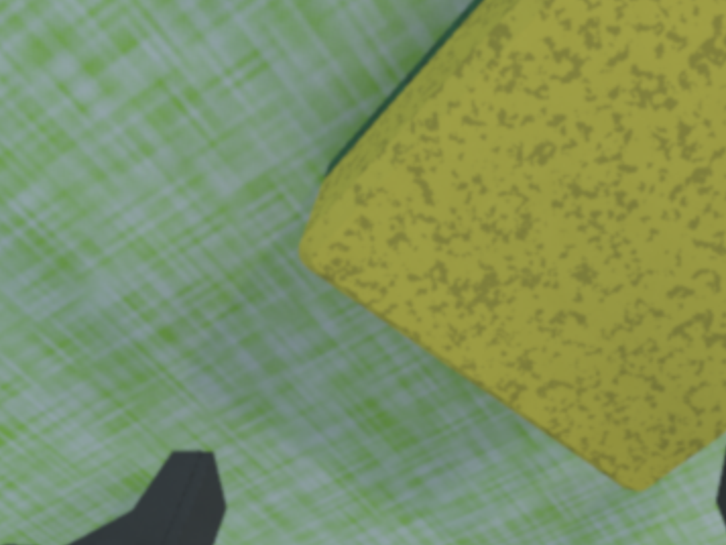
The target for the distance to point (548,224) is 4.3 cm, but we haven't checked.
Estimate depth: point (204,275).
12.4 cm.
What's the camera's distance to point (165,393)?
13.8 cm.
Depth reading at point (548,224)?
8.2 cm.
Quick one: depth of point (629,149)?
7.6 cm.
